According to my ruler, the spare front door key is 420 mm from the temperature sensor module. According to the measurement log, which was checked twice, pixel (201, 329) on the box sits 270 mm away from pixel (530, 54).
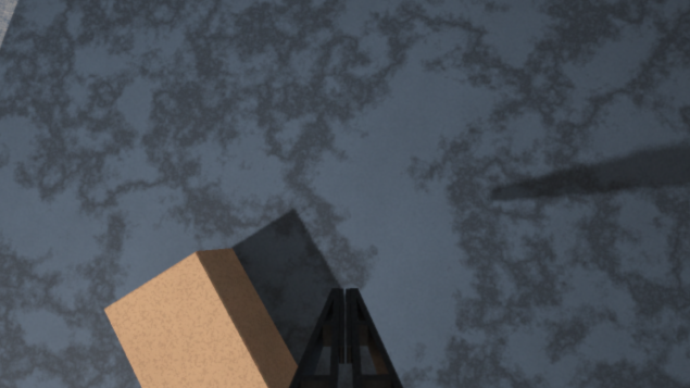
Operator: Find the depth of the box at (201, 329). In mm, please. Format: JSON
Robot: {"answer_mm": 191}
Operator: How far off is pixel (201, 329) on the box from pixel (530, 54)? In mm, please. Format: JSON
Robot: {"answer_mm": 270}
